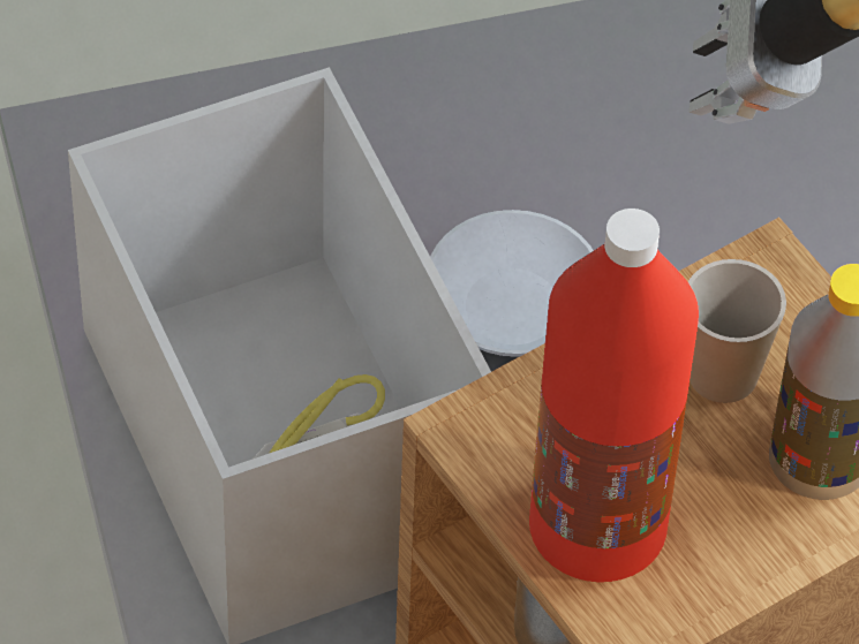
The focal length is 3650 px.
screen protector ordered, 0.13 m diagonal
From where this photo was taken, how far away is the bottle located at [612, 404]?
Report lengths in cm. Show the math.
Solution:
Actual size: about 8.6 cm
Opposite edges: (540, 388), (685, 401)
Size in the image = sqrt((685 - 540)^2 + (401 - 388)^2) = 146 px
Depth = focal length * actual size / size in the image = 3650 * 8.6 / 146 = 215.0 cm
